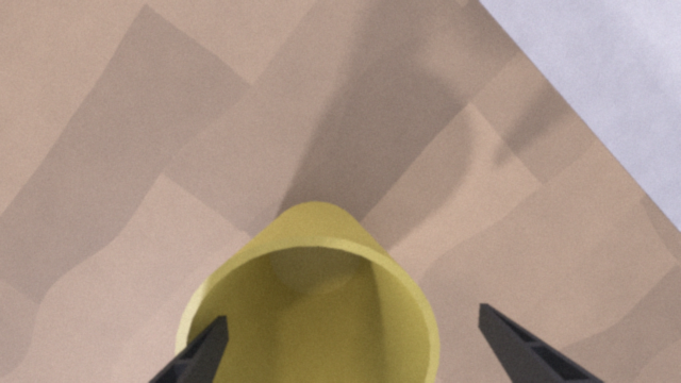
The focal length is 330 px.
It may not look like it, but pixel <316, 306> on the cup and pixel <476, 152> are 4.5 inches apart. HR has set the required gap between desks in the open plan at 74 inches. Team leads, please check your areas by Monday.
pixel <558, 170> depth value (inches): 7
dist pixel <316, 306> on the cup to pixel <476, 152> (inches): 4.5
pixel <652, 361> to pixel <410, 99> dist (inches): 8.8
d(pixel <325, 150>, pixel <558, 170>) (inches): 4.9
